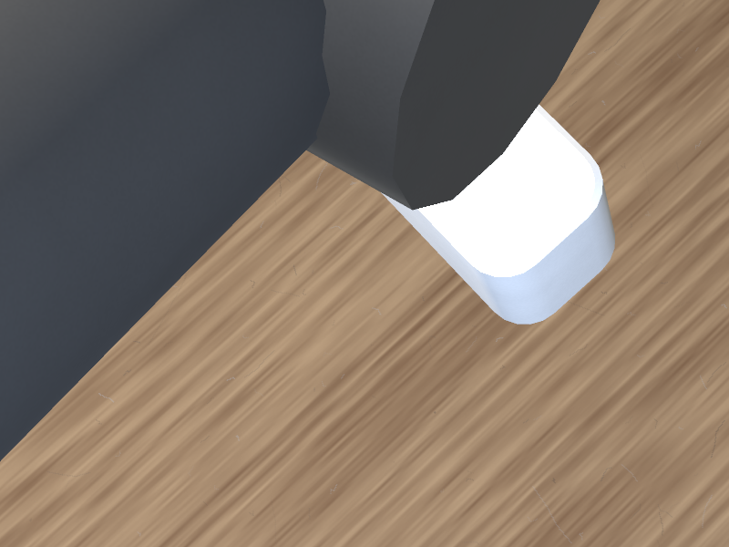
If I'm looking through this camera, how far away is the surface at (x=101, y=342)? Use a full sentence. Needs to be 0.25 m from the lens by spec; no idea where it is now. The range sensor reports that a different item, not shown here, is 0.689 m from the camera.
The z-distance from the camera to the surface at (x=101, y=342) is 0.332 m.

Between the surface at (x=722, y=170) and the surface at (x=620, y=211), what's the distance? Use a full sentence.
The surface at (x=722, y=170) and the surface at (x=620, y=211) are 0.067 m apart.

